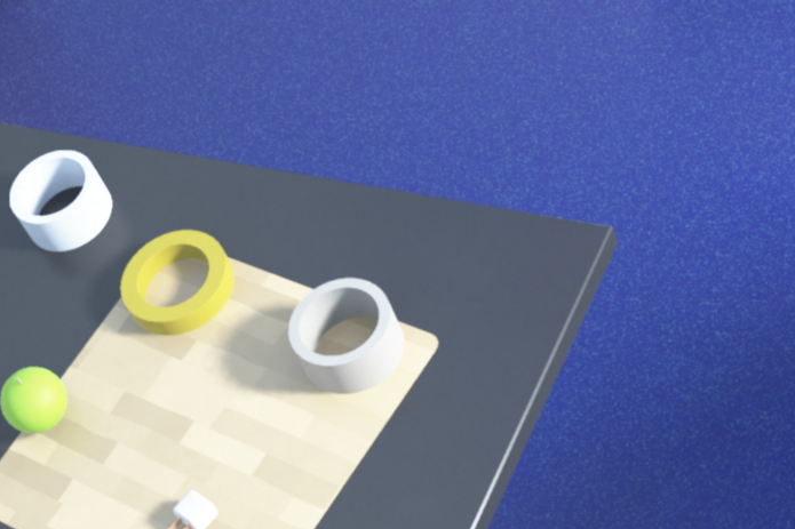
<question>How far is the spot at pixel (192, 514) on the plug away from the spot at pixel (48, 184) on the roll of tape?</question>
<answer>0.47m</answer>
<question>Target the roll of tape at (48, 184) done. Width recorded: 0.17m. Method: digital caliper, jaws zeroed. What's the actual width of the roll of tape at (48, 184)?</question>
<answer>0.17m</answer>
